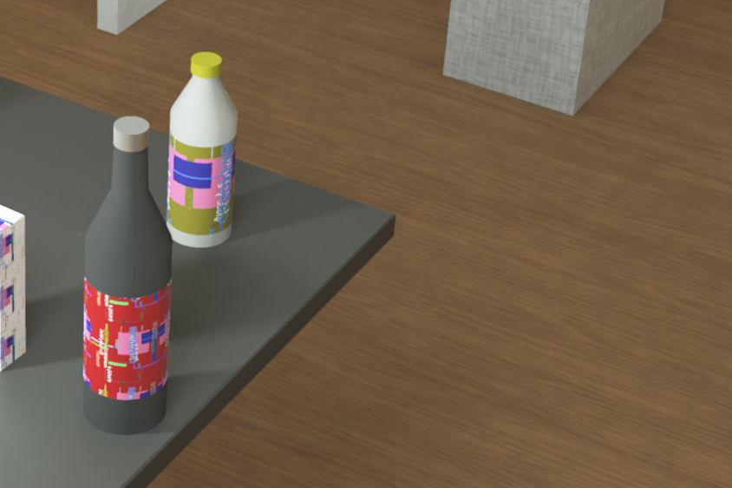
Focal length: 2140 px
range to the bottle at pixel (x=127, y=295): 1.85 m
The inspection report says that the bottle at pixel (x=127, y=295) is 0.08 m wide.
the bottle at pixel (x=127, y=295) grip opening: 0.08 m
